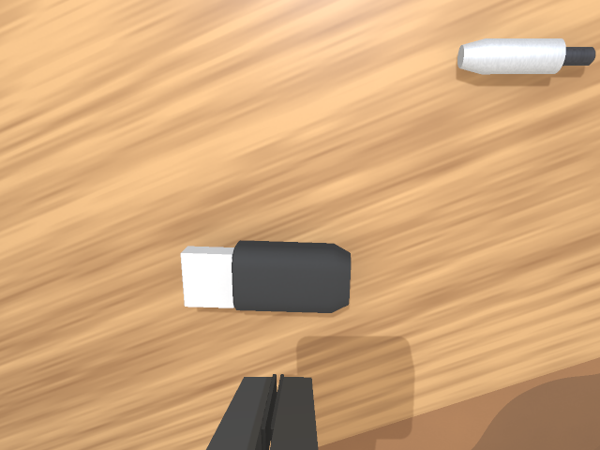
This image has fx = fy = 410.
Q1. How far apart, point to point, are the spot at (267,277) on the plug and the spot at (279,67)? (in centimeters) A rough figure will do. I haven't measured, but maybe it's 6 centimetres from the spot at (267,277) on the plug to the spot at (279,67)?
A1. 7 centimetres

